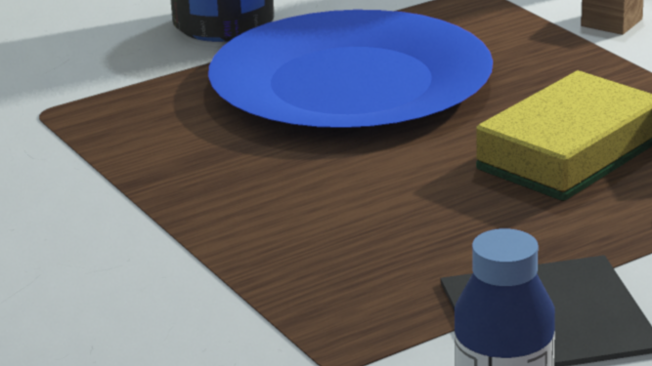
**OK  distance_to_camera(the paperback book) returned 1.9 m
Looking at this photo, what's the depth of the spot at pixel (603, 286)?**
0.963 m.

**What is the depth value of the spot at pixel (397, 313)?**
The spot at pixel (397, 313) sits about 0.954 m away.

